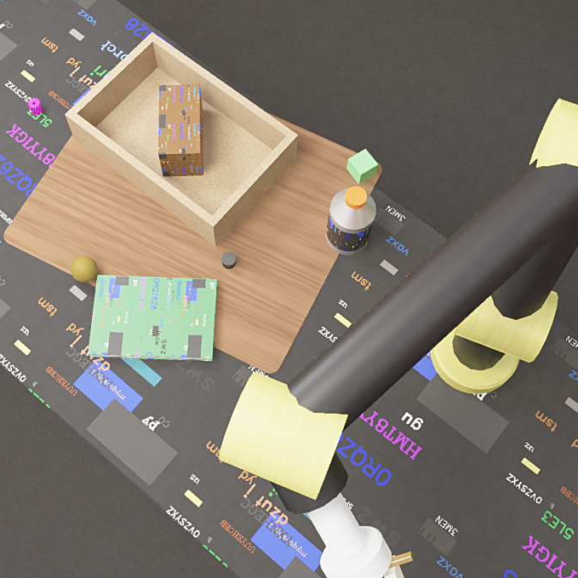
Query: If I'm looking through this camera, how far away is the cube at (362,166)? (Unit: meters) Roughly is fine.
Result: 1.35 m
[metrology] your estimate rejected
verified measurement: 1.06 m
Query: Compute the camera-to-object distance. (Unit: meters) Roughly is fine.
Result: 1.06 m
